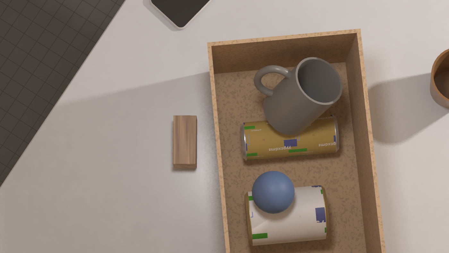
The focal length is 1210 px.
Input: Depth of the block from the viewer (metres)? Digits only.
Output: 1.68
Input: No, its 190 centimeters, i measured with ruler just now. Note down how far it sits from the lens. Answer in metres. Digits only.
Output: 1.9
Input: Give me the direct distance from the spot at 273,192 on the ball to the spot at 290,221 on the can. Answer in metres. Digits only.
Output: 0.08
